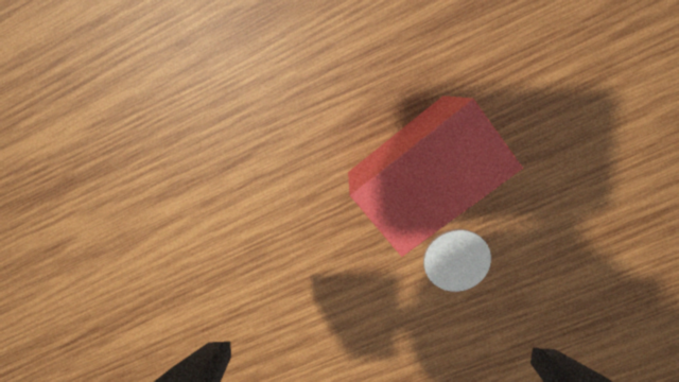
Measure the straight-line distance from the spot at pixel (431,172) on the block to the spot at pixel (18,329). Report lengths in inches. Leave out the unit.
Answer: 6.8
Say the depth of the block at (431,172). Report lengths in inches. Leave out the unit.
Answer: 4.2
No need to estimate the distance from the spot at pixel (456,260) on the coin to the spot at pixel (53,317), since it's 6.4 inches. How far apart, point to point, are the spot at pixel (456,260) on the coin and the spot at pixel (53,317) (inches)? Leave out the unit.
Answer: 6.4
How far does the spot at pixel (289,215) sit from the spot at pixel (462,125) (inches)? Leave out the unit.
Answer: 2.8
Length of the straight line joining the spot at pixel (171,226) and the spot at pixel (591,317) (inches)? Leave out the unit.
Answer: 6.7
